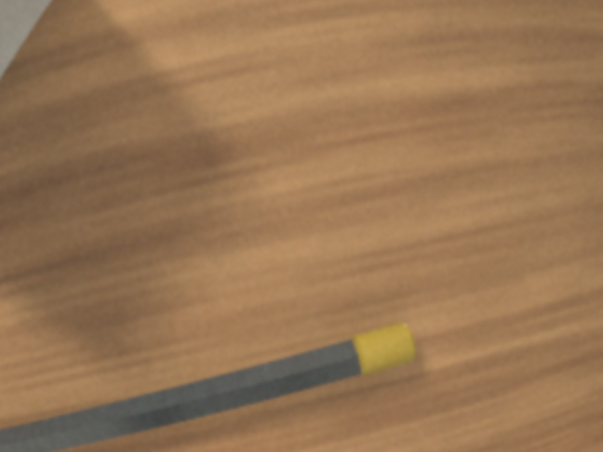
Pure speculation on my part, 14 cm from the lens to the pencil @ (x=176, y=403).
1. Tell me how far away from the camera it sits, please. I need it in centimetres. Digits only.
11.2
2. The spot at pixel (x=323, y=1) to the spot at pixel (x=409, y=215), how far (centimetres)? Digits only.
5.2
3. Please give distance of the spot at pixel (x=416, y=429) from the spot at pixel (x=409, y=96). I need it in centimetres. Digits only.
8.6
